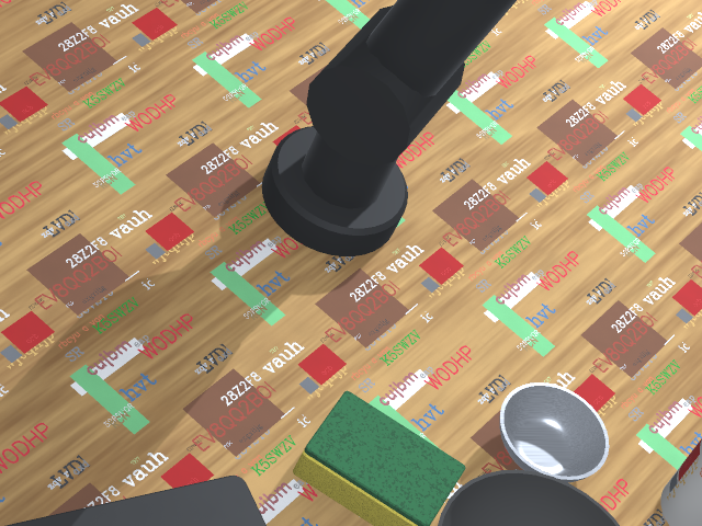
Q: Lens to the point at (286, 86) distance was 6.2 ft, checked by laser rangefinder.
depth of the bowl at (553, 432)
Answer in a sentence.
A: The distance between the lens and the bowl at (553, 432) is 5.7 ft.
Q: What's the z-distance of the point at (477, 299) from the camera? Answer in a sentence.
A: Along the camera's viewing axis, the point at (477, 299) is 5.9 ft out.
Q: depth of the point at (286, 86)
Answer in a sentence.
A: In camera coordinates, the point at (286, 86) has a depth of 6.2 ft.
